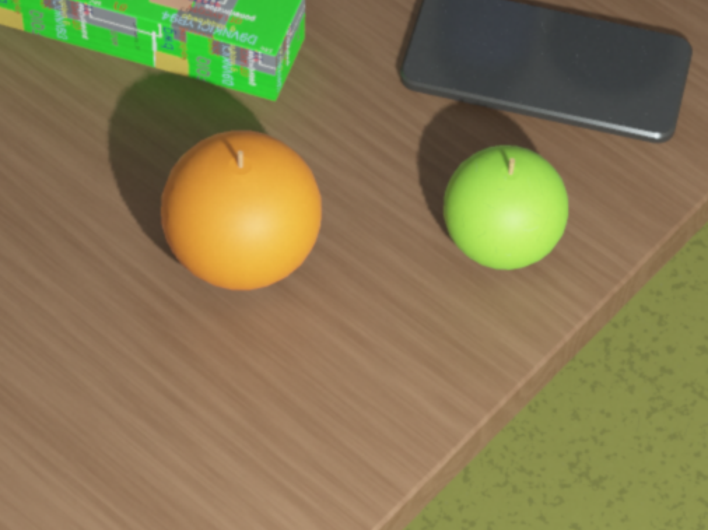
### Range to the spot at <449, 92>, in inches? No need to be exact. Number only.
49

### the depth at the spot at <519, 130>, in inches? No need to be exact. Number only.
49

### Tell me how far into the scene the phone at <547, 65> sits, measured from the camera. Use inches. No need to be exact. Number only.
49

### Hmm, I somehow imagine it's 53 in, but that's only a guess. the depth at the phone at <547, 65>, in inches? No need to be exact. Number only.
49

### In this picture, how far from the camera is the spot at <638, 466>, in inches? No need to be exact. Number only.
74

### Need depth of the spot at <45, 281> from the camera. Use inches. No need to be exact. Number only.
46

